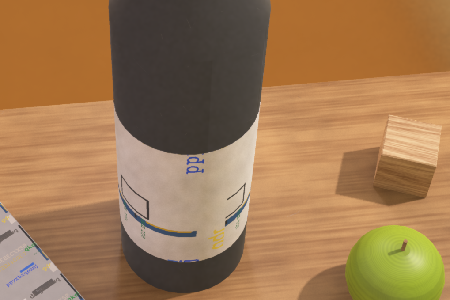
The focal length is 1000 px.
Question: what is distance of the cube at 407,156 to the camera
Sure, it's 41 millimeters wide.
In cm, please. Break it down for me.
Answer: Actual size = 4.1 cm, as given
Endpoints: (379, 150), (436, 162)
Size in pixels = sqrt((436 - 379)^2 + (162 - 150)^2) = 58 px
Distance from the camera = focal length * actual size / size in pixels = 1000 * 4.1 / 58 = 70.7 cm
